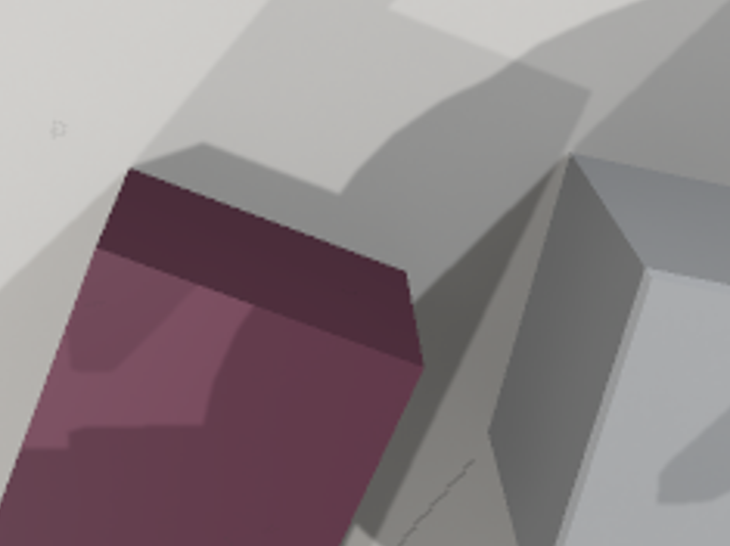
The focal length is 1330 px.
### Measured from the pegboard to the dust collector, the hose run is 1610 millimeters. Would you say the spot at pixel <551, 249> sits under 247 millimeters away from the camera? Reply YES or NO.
YES

